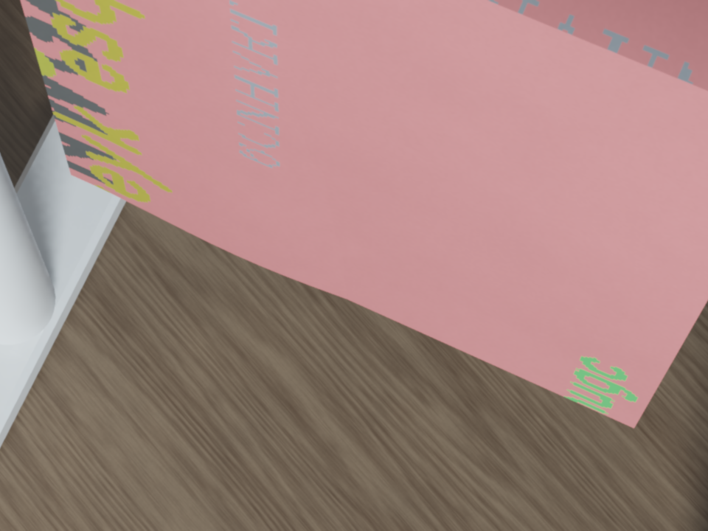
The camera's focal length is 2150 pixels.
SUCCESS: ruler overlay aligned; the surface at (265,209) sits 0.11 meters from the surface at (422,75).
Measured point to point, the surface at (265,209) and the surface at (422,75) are 0.11 meters apart.
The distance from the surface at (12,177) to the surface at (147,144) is 0.371 meters.
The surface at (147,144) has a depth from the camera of 0.488 meters.
